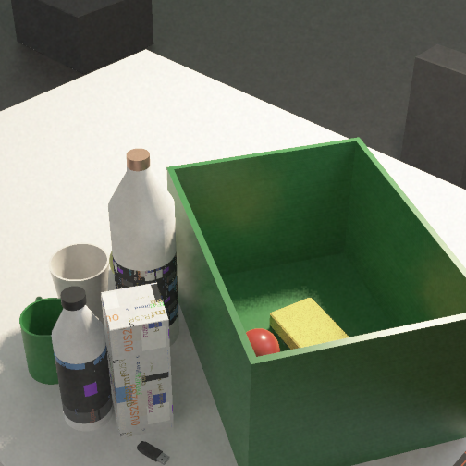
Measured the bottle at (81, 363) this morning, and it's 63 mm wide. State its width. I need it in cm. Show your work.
Real span: about 6.3 cm (as stated)
Answer: 6.3 cm
